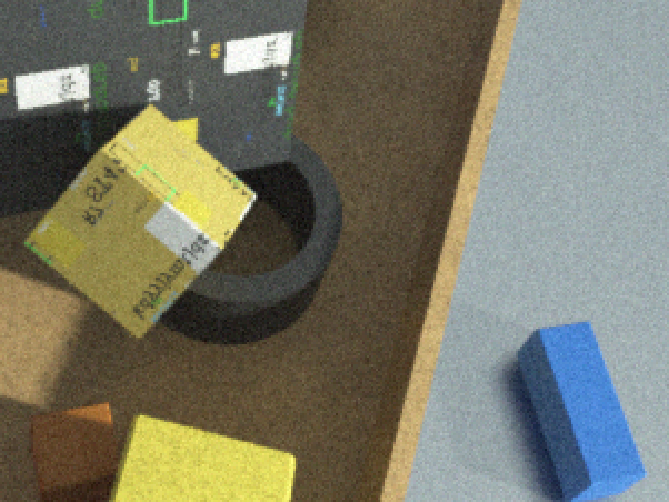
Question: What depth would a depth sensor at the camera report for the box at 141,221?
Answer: 45.5 centimetres

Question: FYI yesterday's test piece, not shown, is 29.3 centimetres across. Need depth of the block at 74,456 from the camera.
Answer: 49.5 centimetres

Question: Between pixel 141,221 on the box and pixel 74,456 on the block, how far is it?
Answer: 11.2 centimetres

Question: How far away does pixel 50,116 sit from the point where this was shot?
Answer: 48.4 centimetres

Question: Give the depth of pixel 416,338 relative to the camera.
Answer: 52.4 centimetres

